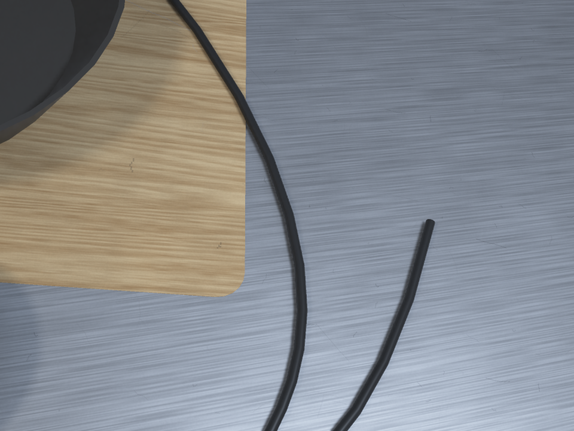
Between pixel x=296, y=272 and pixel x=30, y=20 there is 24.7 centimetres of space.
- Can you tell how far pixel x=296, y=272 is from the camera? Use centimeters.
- About 47 centimetres.
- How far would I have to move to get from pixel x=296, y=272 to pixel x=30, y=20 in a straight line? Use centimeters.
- 24.7 centimetres.
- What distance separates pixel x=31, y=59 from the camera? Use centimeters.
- About 51 centimetres.
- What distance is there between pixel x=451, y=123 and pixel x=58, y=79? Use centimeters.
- About 27.1 centimetres.
